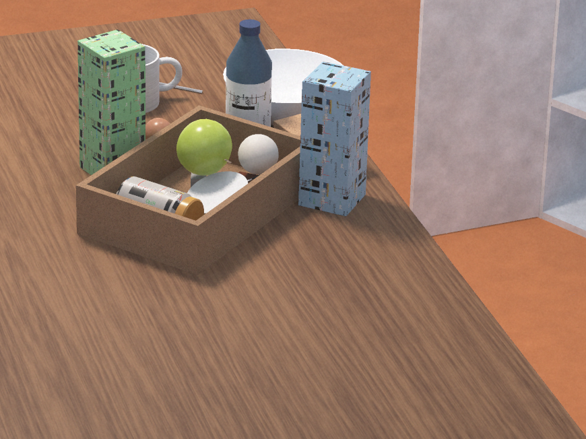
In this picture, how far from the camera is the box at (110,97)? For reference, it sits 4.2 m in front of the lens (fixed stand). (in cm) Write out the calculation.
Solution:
Distance from the camera = 420.0 cm (given)
There's nothing to calculate: the depth is 420.0 cm.
